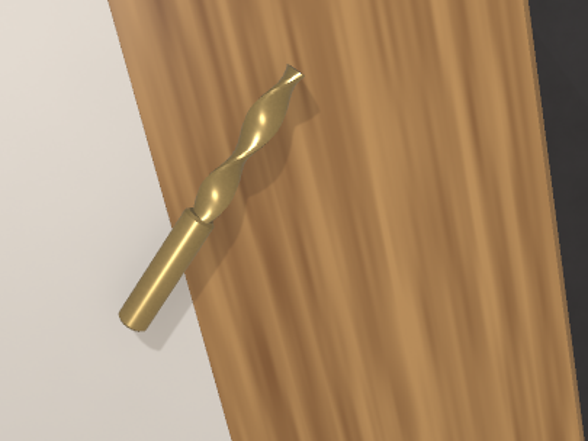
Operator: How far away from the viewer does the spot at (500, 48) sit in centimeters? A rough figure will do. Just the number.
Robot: 19
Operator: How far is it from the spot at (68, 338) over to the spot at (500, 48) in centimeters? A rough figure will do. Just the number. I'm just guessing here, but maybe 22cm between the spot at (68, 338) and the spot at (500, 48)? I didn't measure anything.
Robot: 13
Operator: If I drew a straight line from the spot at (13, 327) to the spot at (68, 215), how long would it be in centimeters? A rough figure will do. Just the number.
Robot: 3
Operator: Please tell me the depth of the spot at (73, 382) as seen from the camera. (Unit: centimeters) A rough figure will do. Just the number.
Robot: 20
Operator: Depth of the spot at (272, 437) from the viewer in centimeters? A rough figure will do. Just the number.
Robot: 22
